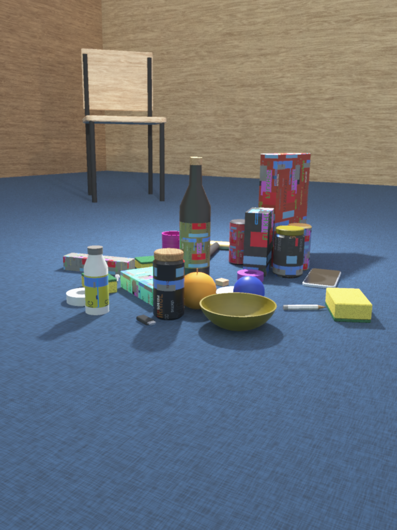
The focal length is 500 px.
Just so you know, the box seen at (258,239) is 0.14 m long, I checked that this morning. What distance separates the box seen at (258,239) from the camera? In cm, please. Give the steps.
True size = 14.0 cm, as given
Edge pixels: (256, 270), (259, 207)
Size in pixels = √((259 − 256)² + (270 − 207)²) = 63 px
Distance from the camera = focal length × true size ÷ size in pixels = 500 × 14.0 ÷ 63 = 111.1 cm
